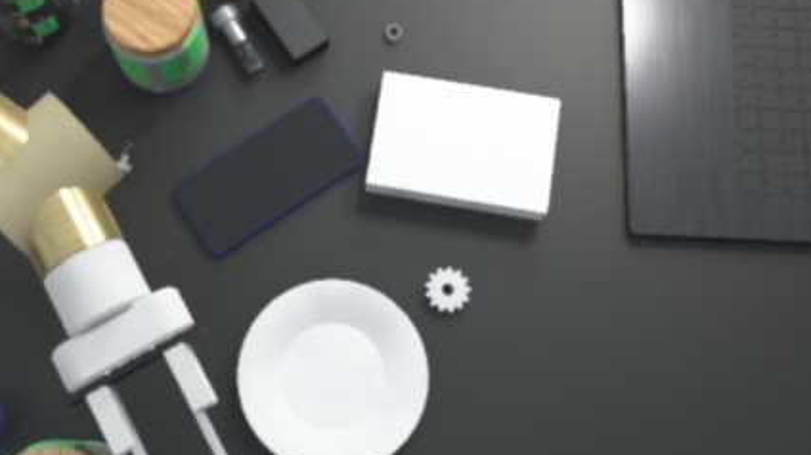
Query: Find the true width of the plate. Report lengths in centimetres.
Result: 15.3
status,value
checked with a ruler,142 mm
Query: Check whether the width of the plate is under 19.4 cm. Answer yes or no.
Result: Yes
